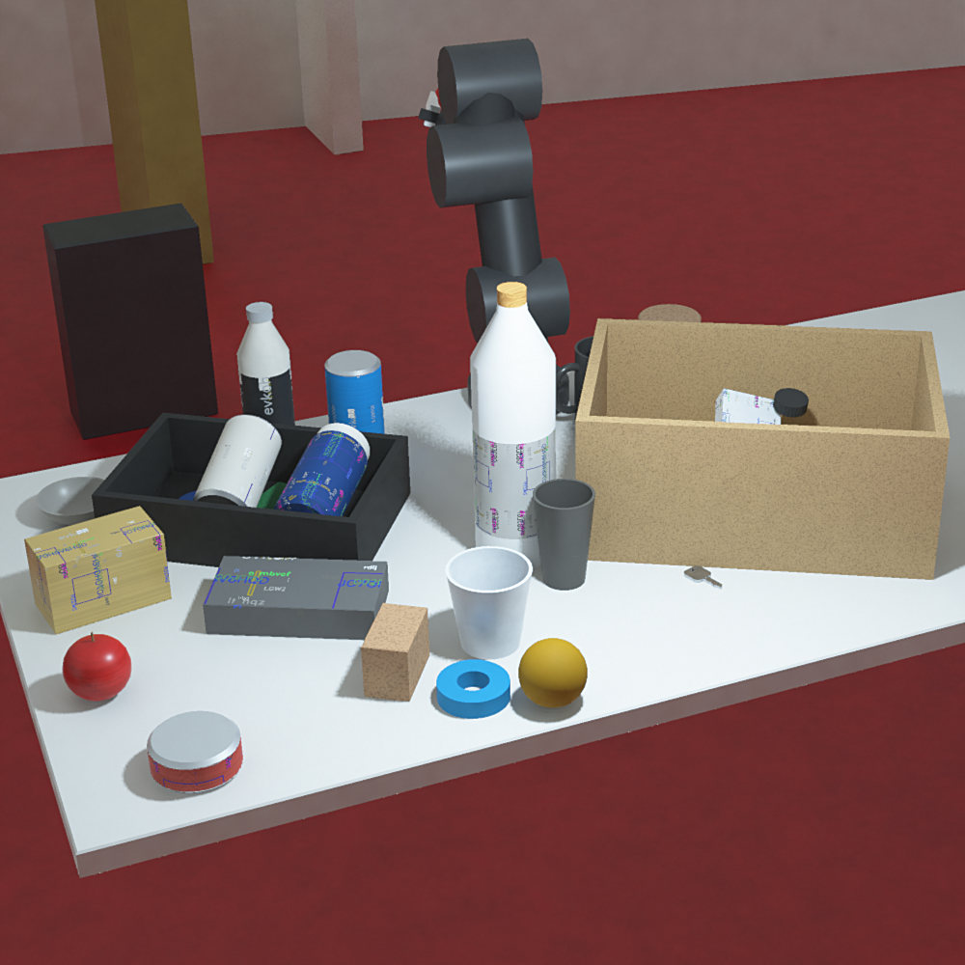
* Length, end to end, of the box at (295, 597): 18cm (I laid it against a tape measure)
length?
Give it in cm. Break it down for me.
Actual size = 18.0 cm (as stated)
So the length is 18.0 cm.
